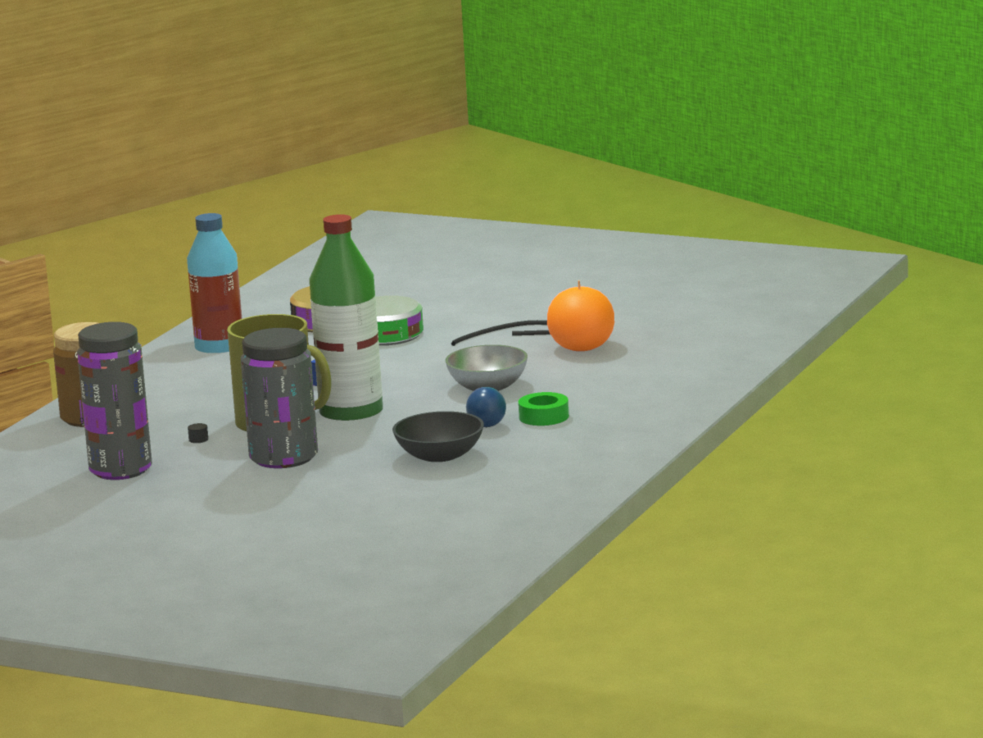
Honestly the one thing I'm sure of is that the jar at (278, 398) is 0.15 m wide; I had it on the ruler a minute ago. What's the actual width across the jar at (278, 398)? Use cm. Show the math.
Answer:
Actual size = 15.0 cm (your figure)
Answer: 15.0 cm
